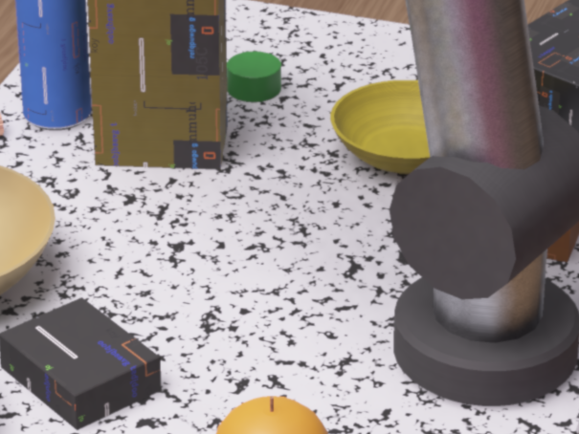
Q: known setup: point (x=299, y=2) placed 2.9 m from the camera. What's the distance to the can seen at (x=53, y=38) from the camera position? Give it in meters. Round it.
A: 1.5
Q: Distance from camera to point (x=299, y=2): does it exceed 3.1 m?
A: No
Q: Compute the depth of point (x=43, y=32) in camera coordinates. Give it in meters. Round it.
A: 1.5
